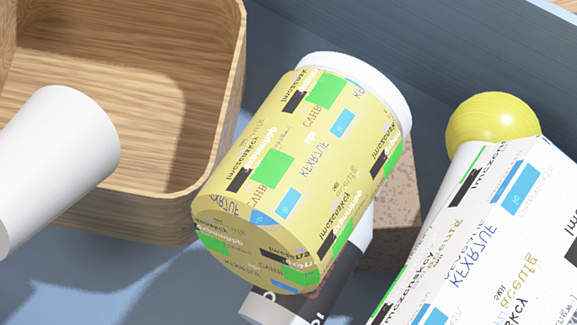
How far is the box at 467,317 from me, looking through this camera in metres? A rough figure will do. 0.69 meters
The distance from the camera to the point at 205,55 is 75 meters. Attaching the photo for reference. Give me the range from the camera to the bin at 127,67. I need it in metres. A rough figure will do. 0.97 meters
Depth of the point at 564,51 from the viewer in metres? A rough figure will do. 0.84 meters
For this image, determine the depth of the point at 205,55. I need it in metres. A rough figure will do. 75 meters can't be right. It looks like about 0.98 meters.
